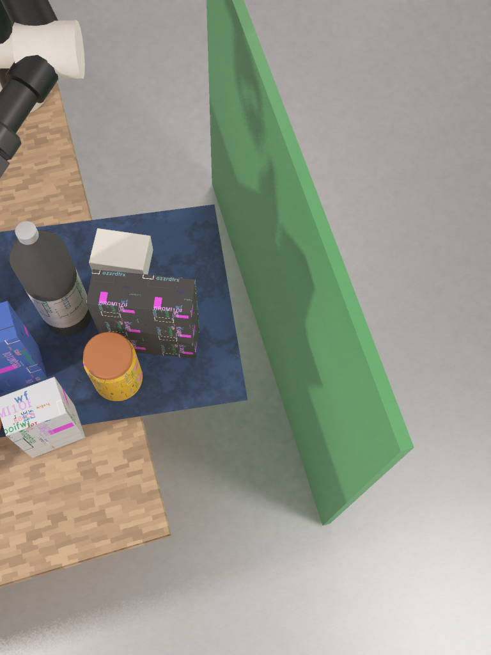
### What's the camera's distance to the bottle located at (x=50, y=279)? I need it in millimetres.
1127

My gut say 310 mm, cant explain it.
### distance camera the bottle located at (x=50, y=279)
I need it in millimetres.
1127

